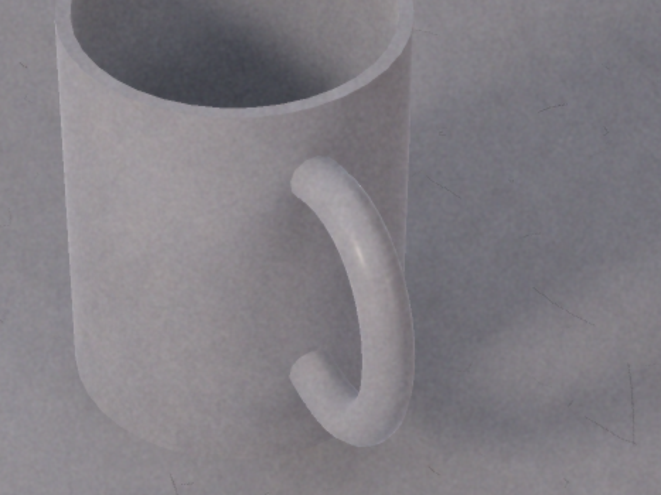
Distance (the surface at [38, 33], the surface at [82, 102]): 15.9 cm
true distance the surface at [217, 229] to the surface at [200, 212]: 0.5 cm
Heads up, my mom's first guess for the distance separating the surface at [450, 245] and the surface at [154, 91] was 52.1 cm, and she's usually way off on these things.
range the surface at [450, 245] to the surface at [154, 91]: 8.2 cm
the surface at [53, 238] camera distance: 63.5 cm
